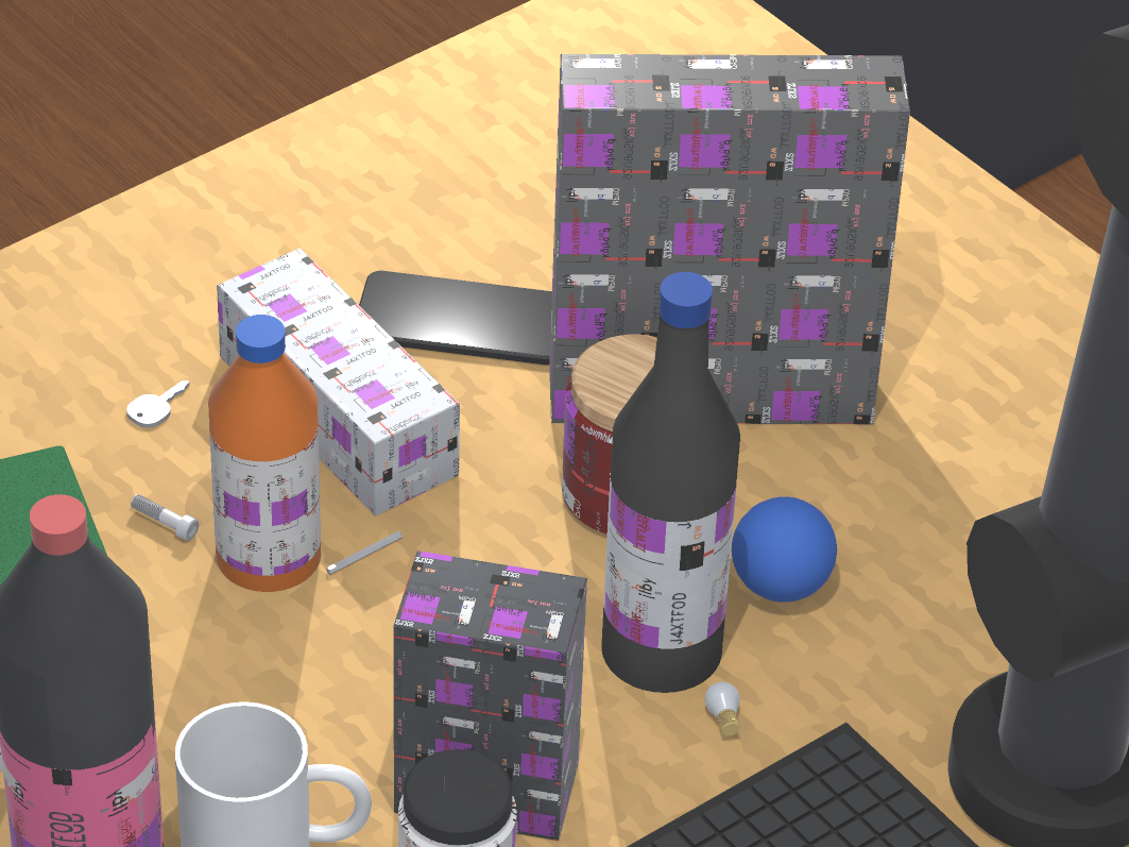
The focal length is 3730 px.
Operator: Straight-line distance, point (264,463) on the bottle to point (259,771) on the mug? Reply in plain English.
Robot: Between point (264,463) on the bottle and point (259,771) on the mug, the distance is 0.2 metres.
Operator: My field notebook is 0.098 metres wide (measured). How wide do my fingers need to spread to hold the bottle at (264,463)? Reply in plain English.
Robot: In reality, the bottle at (264,463) is 0.07 metres wide.
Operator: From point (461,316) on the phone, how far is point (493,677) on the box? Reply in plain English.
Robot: The Euclidean distance from point (461,316) on the phone to point (493,677) on the box measures 0.47 metres.
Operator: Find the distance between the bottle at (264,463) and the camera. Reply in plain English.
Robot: Measured from the camera, the bottle at (264,463) is 2.3 metres away.
